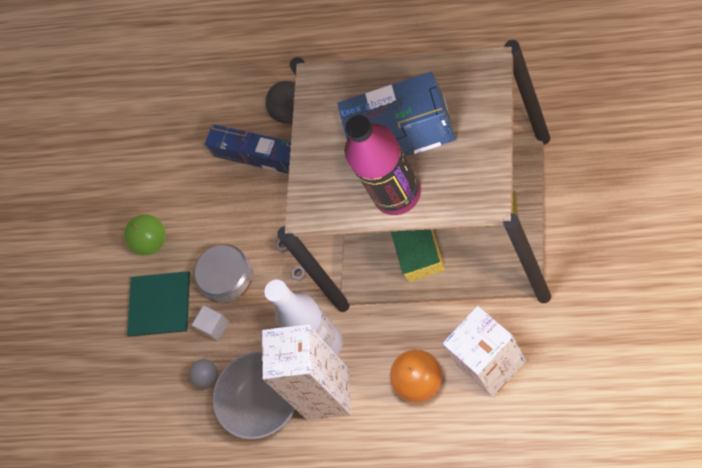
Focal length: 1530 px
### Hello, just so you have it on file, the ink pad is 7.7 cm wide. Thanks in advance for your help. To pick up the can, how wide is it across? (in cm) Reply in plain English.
I'd estimate 8 cm.

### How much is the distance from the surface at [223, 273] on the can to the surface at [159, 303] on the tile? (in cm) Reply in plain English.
They're about 12 cm apart.

